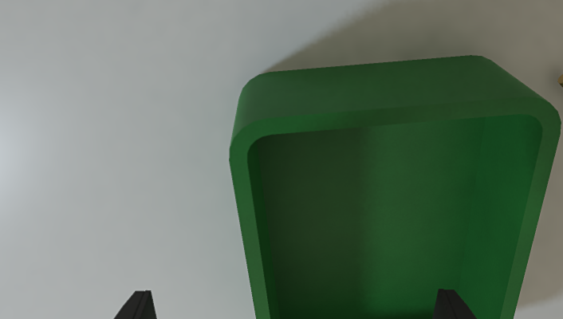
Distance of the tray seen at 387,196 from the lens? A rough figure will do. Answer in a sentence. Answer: Relative to the camera, the tray seen at 387,196 sits at a depth of 22 cm.
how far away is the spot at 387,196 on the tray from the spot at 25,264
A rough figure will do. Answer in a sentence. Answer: Measured point to point, the spot at 387,196 on the tray and the spot at 25,264 are 20 cm apart.
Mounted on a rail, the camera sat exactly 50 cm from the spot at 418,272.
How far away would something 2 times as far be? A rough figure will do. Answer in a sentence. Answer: That would be 100 cm.
